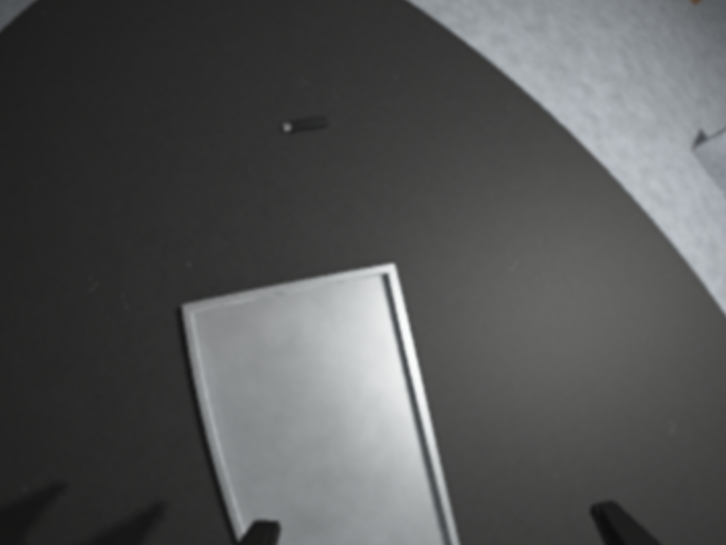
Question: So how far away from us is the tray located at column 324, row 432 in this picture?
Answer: Approximately 35.8 cm

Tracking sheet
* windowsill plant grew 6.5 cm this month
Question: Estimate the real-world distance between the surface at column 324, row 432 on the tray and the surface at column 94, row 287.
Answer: Approximately 26 cm

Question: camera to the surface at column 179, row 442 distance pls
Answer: Approximately 34.2 cm

